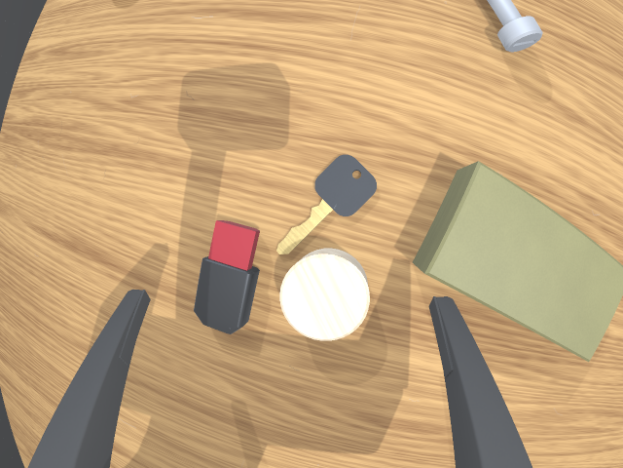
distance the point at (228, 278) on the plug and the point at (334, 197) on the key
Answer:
0.059 m.
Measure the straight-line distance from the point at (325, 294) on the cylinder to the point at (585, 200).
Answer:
0.143 m.
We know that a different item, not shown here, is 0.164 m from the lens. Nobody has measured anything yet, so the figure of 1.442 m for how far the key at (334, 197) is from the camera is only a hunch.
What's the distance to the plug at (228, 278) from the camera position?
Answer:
0.137 m.
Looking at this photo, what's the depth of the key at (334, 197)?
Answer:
0.139 m.
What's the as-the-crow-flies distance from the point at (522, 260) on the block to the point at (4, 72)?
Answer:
0.645 m.
